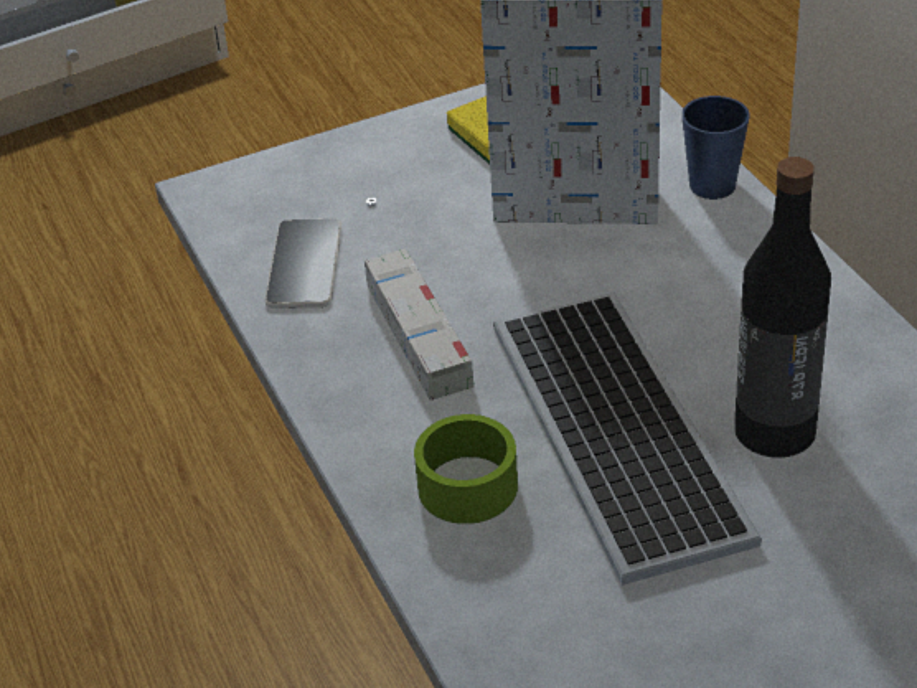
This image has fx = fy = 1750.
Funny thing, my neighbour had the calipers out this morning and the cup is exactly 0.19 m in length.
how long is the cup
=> 0.19 m
